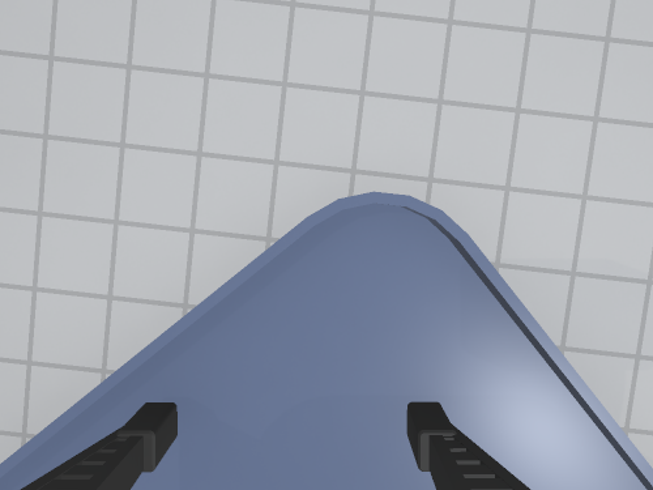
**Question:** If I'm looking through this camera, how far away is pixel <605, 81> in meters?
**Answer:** Somewhere near 0.11 m.

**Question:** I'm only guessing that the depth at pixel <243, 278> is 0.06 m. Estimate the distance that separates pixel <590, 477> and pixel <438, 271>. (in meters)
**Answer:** That's roughly 0.07 m.

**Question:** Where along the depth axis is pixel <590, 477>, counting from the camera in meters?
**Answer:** Maybe 0.11 m.

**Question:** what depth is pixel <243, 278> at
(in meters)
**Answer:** About 0.1 m from the camera.

